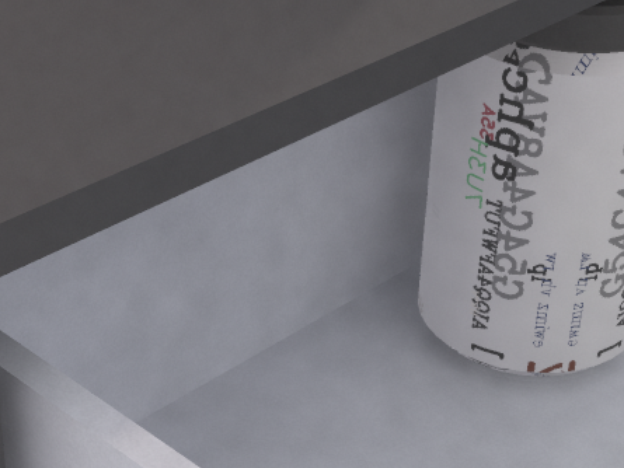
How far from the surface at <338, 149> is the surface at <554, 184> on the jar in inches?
3.1 in

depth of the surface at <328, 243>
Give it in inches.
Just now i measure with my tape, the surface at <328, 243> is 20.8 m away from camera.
I think there's been a mix-up: it looks like 20.8 in, not 20.8 m.

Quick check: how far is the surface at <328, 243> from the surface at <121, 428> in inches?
9 in

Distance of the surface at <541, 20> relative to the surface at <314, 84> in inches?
3.5 in

